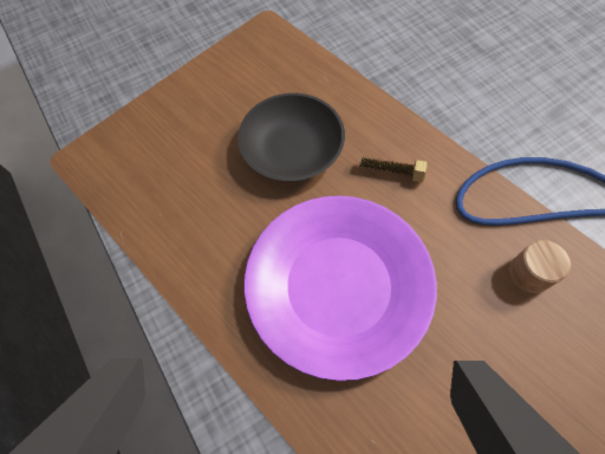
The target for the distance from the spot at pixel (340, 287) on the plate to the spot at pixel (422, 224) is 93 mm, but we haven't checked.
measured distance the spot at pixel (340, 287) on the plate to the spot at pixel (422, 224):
95 mm
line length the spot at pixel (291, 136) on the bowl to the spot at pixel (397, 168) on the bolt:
107 mm
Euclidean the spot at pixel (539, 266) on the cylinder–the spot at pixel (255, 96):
306 mm
